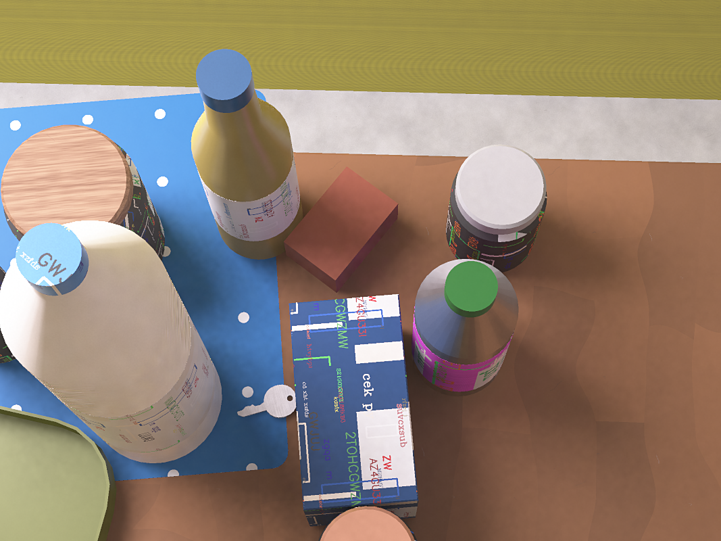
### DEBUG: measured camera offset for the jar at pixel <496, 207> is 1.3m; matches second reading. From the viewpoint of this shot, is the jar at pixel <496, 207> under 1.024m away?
no

